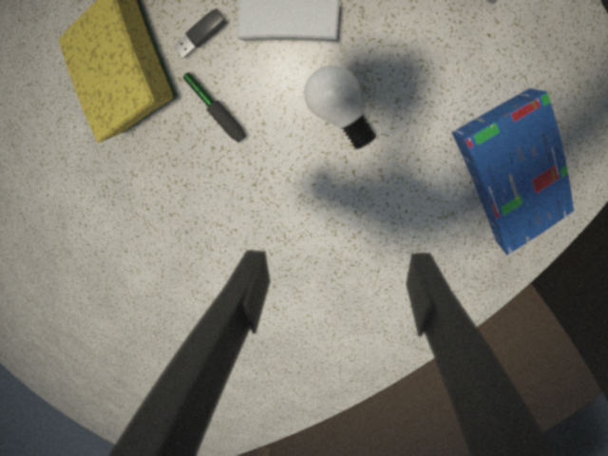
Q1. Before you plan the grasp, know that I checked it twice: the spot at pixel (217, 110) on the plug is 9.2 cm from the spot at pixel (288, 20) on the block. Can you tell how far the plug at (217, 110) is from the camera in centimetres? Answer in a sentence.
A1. The plug at (217, 110) is at a depth of 22.4 cm.

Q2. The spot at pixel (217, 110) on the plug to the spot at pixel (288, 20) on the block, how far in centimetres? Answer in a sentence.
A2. Measured point to point, the spot at pixel (217, 110) on the plug and the spot at pixel (288, 20) on the block are 9.2 cm apart.

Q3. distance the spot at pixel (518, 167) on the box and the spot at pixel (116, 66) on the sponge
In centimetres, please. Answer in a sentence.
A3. The distance from the spot at pixel (518, 167) on the box to the spot at pixel (116, 66) on the sponge is 34.6 cm.

